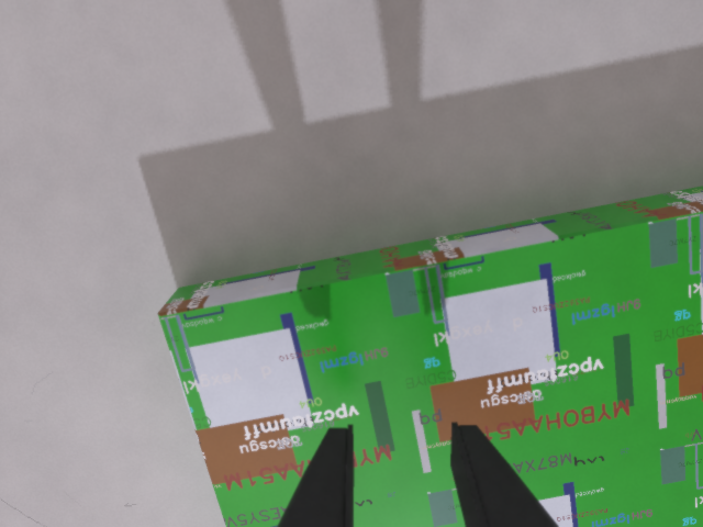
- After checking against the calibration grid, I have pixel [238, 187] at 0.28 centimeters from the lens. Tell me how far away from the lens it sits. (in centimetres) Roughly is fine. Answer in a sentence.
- I think there's been a mix-up: it looks like 17 centimeters, not 0.28 centimeters.
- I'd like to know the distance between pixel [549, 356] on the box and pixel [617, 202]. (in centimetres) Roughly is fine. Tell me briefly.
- Looks like 5 centimeters.
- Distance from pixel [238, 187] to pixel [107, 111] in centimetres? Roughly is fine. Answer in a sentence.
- That's roughly 4 centimeters.
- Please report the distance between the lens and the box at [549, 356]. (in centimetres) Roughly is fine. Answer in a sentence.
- Its depth is about 17 centimeters.
